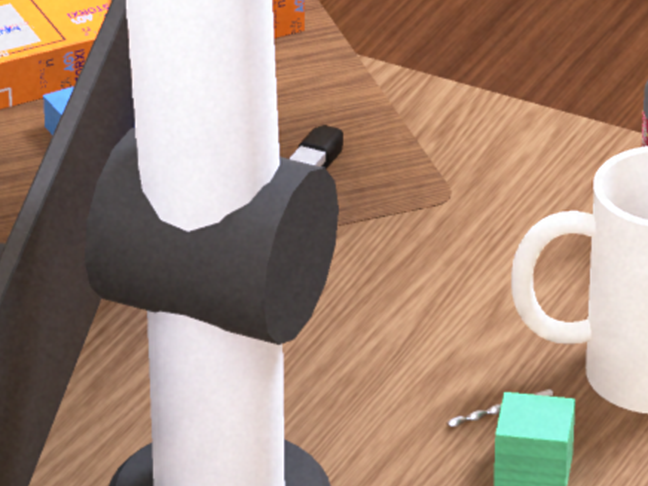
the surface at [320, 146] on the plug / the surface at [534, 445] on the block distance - 0.28 m
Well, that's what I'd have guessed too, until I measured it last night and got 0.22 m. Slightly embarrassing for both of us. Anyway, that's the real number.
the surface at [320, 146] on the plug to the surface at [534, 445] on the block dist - 0.22 m
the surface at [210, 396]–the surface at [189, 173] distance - 0.09 m
